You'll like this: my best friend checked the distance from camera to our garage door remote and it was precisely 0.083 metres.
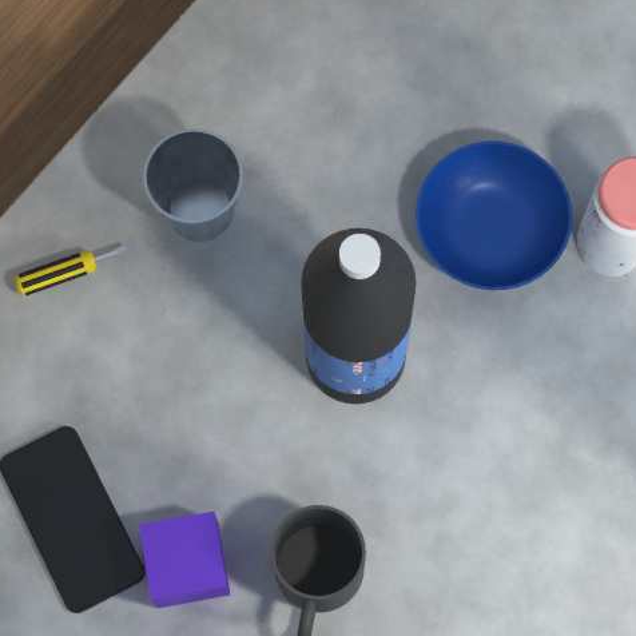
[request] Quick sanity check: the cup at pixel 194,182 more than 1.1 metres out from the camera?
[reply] Yes.
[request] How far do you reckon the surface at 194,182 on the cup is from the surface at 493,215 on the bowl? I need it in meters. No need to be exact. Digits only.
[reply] 0.3
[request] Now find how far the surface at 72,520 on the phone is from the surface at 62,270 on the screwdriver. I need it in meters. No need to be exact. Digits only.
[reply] 0.2
